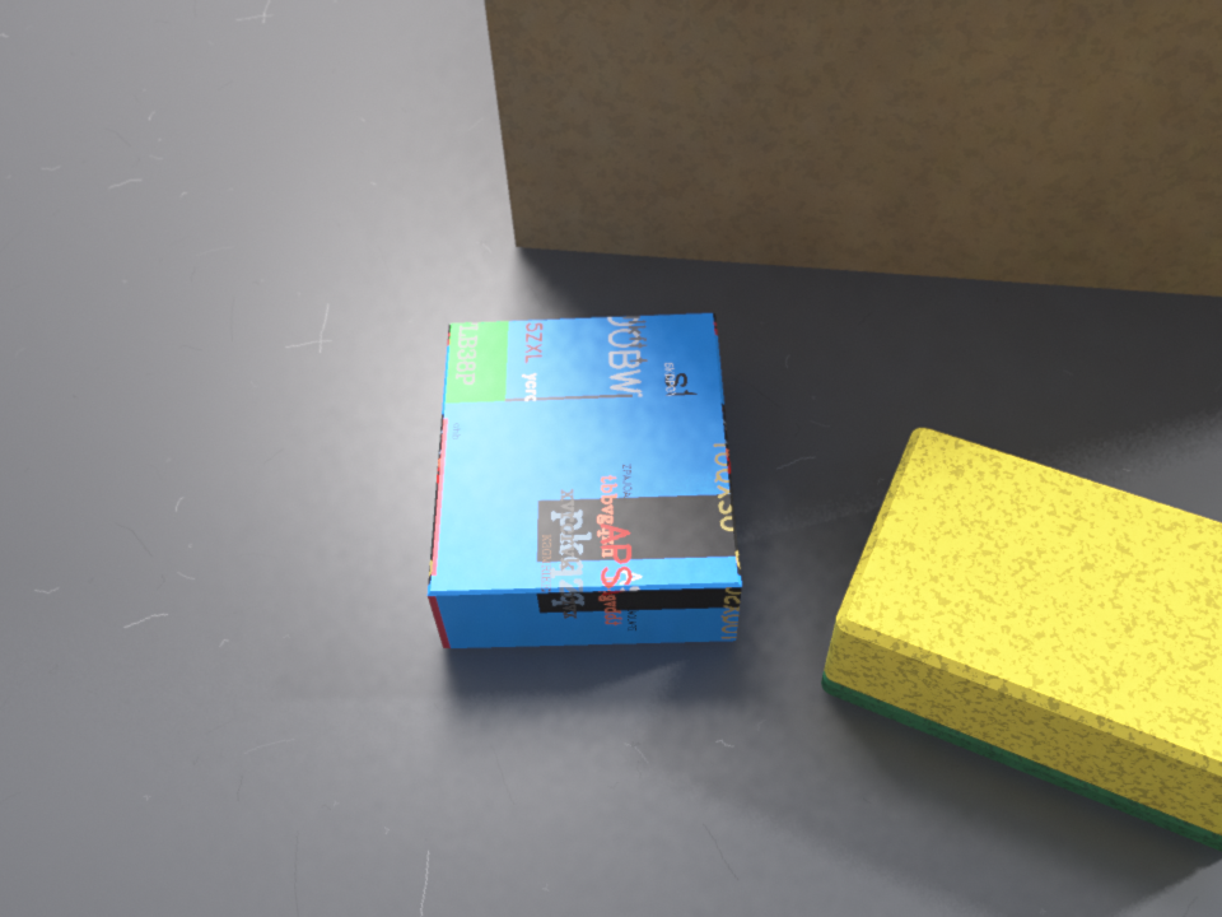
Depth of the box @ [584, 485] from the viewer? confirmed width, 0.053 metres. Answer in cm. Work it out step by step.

Physical size ≈ 5.3 cm, as given
Edge pixels: (436, 484), (729, 477)
Size in pixels = √((729 − 436)² + (484 − 477)²) = 293 px
Focal length ≈ 1220 px
Distance = focal length × physical size / size in pixels = 1220 × 5.3 / 293 = 22.1 cm
